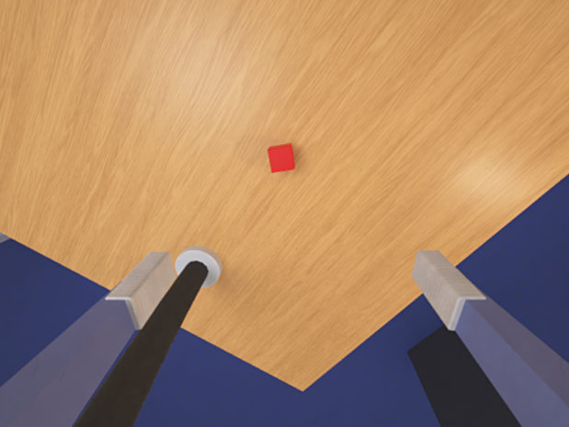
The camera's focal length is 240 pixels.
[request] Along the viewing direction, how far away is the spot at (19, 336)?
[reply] roughly 183.8 centimetres
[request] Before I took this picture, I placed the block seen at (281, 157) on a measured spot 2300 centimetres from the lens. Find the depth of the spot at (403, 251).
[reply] roughly 46.9 centimetres
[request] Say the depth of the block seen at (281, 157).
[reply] About 37.6 centimetres, going by the photo. Is 2300 centimetres a typo?
